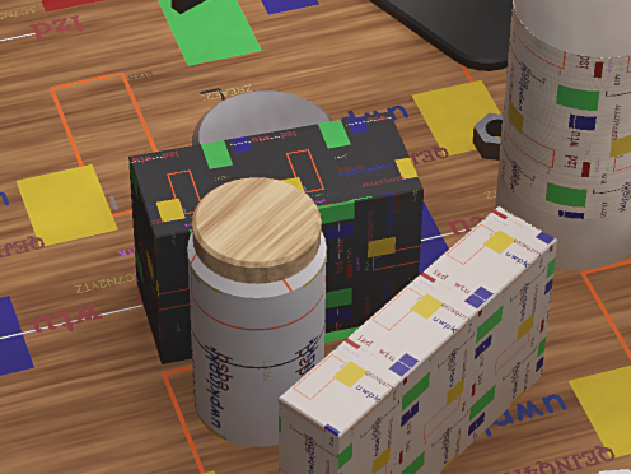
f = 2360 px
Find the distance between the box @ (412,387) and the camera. Approx. 113.9 cm.
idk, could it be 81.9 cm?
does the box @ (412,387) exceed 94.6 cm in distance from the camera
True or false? True.
